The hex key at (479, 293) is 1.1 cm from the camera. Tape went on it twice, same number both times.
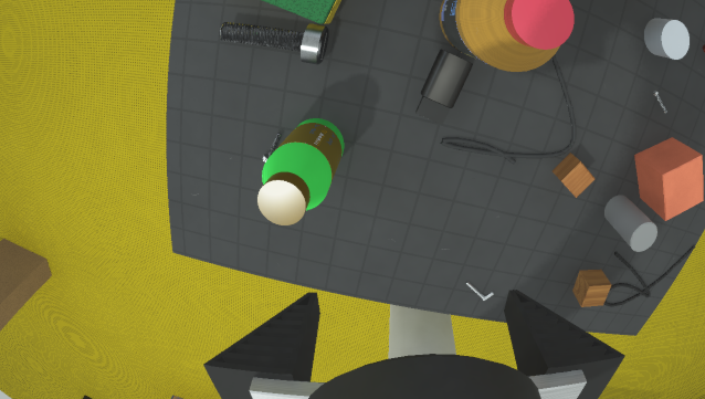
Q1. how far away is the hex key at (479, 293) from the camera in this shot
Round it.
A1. It looks closer to 37 cm, so I'd double-check that 1.1 cm.

